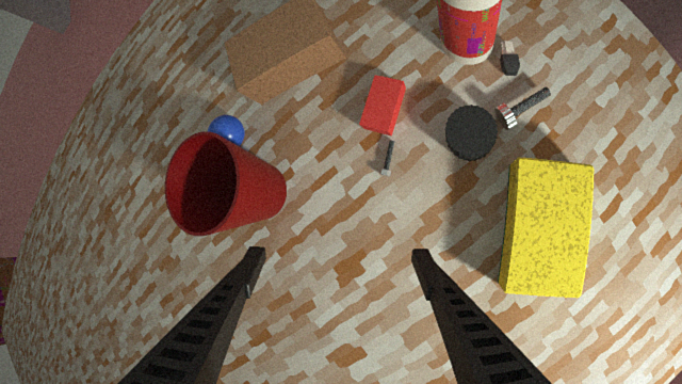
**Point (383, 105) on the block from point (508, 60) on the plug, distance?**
~5.2 inches

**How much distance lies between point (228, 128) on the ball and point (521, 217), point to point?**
11.6 inches

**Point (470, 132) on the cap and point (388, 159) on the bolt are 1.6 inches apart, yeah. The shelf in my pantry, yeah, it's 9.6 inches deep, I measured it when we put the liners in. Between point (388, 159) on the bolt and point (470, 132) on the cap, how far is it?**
I get 1.6 inches.

